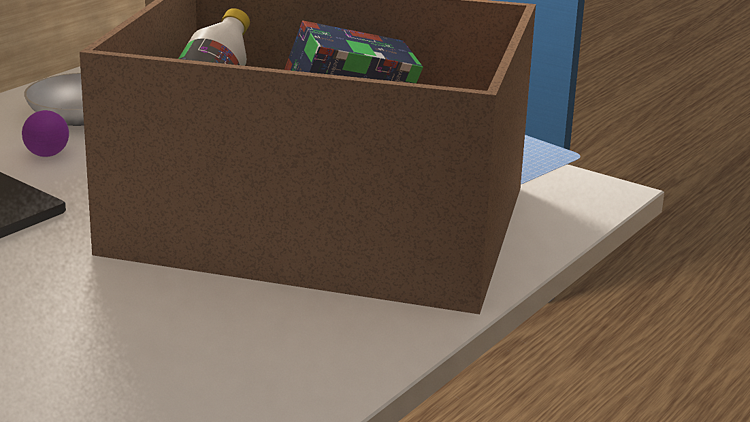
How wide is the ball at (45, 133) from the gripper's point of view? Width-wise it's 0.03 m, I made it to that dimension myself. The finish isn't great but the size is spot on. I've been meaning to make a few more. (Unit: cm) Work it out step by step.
Actual span ≈ 3.0 cm, as given
So the width is 3.0 cm.
